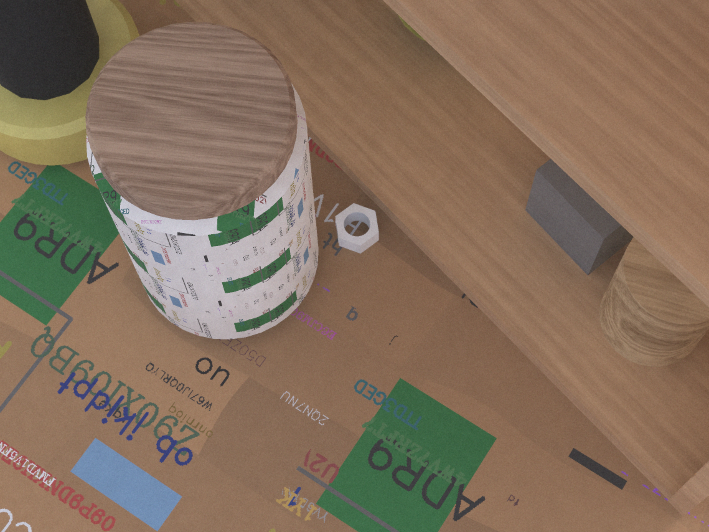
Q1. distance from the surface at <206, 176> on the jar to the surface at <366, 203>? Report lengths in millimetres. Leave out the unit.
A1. 167

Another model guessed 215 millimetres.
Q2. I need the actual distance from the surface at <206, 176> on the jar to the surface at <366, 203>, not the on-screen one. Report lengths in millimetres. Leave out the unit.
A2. 167

